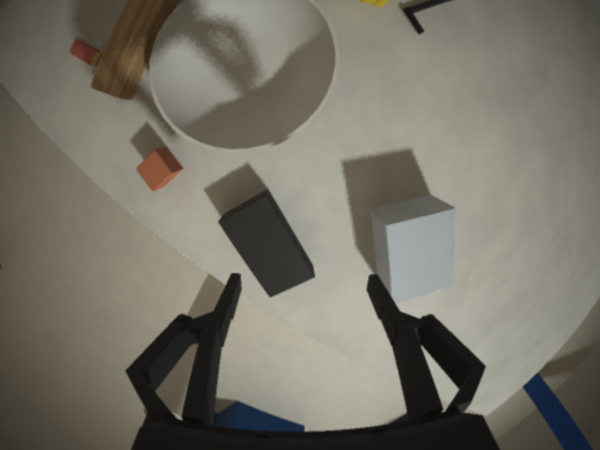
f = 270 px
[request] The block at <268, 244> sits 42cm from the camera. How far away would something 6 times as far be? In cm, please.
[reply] 252cm
